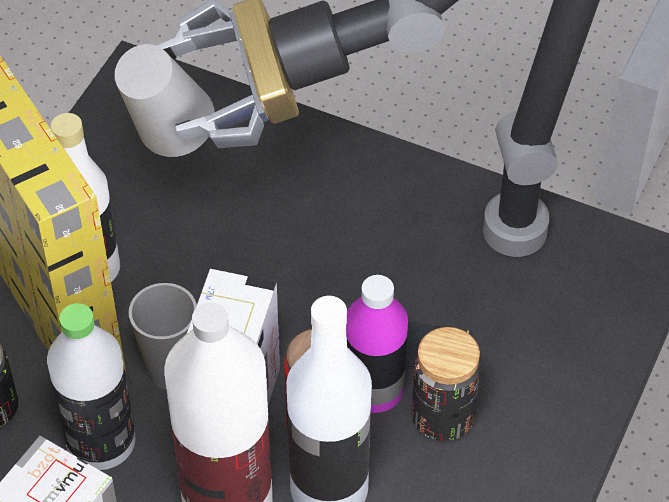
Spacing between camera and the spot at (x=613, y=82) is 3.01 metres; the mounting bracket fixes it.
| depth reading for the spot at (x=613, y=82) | 3.01 metres. |
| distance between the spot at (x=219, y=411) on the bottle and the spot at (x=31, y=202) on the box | 0.23 metres. |
